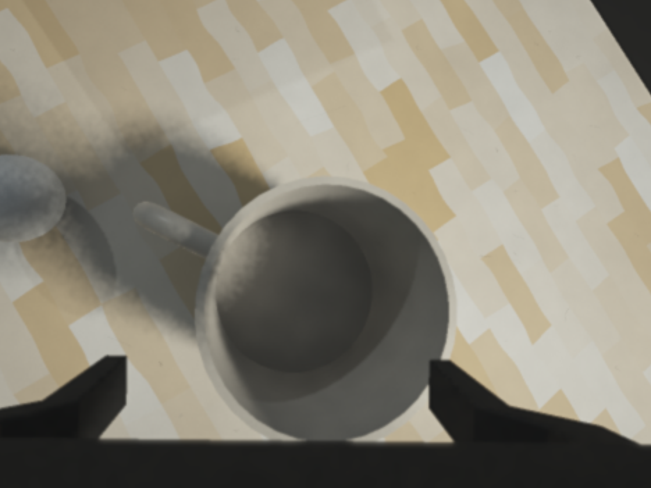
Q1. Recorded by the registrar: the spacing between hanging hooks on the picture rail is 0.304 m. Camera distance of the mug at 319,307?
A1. about 0.205 m

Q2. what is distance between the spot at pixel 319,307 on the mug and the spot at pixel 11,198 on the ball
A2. about 0.15 m

